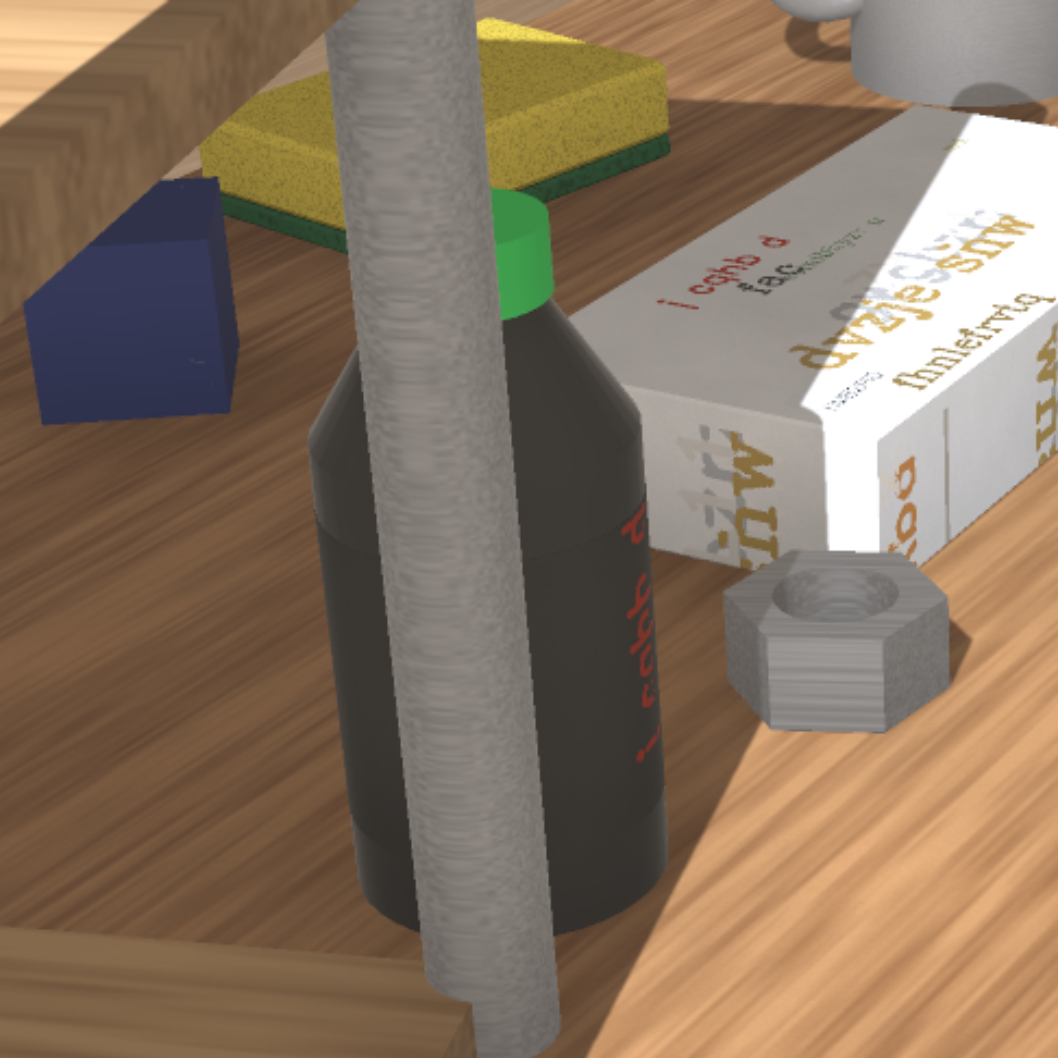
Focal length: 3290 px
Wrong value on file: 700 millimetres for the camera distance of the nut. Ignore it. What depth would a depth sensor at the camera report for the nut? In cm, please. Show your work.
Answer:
Actual size ~ 4.3 cm
Endpoints: (726, 642), (948, 642)
Size in pixels = 948 - 726 = 222 px
Distance from the camera = focal length * actual size / size in pixels = 3290 * 4.3 / 222 = 63.7 cm
